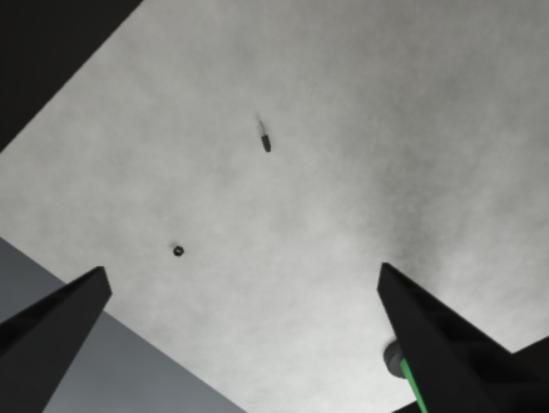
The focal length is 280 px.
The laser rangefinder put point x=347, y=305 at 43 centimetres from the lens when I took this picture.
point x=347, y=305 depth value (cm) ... 43
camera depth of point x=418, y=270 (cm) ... 40.9
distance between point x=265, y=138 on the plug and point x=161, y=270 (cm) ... 23.3
